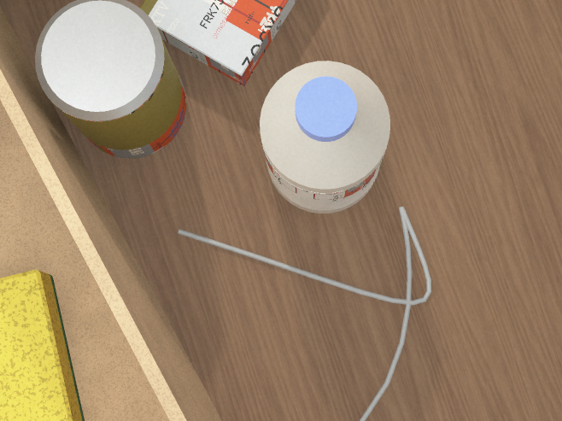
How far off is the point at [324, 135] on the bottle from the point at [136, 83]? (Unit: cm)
10.3cm
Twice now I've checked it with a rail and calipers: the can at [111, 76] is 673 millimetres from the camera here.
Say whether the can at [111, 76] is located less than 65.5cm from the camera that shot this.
nope
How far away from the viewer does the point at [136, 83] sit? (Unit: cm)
67.2cm
